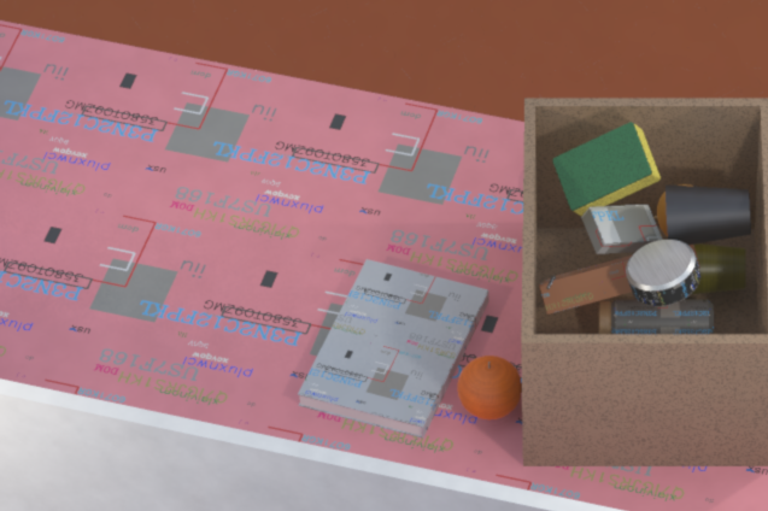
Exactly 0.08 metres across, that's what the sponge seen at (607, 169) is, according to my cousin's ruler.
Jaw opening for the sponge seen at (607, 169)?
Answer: 0.08 metres.
